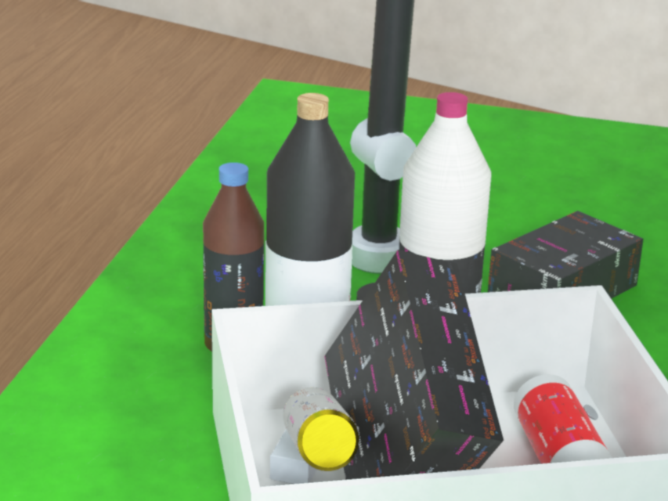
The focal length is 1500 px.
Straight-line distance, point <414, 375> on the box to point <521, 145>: 0.9 metres.
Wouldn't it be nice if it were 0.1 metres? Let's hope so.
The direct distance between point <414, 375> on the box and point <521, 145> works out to 0.9 metres.
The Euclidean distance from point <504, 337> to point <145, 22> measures 3.4 metres.
